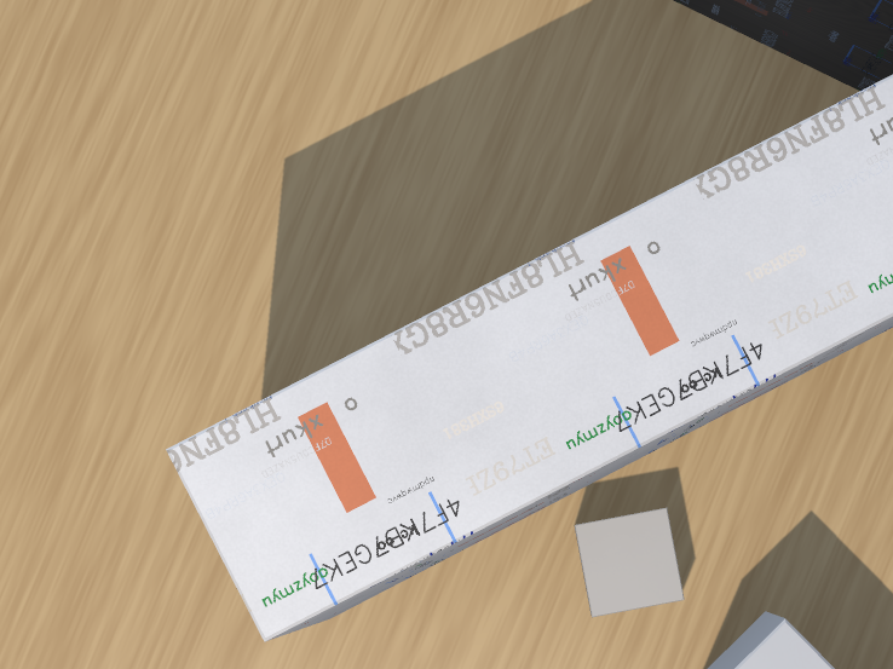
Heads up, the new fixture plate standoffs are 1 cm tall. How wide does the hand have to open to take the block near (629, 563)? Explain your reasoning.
Distance from the camera ≈ 77.8 cm
Opposite edges: (583, 571), (674, 554)
Size in pixels = √((674 − 583)² + (571 − 554)²) = 93 px
Focal length ≈ 2470 px
Actual size = distance from the camera × size in pixels ÷ focal length = 77.8 × 93 ÷ 2470 = 2.9 cm
